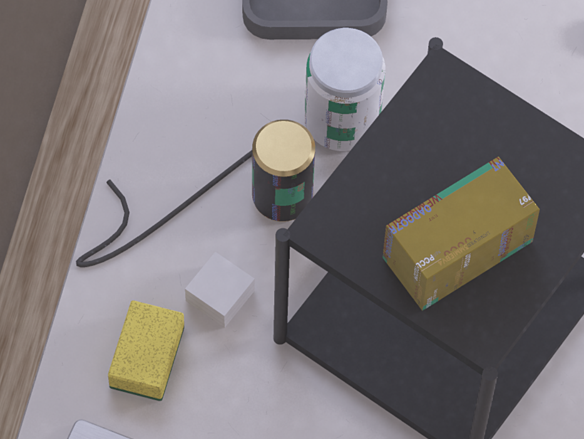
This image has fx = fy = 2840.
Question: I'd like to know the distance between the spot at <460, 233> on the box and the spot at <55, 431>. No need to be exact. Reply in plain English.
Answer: My estimate is 0.5 m.

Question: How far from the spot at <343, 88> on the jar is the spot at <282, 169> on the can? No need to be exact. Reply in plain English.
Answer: My estimate is 0.1 m.

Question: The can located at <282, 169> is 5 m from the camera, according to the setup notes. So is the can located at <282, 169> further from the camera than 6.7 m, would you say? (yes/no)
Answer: no

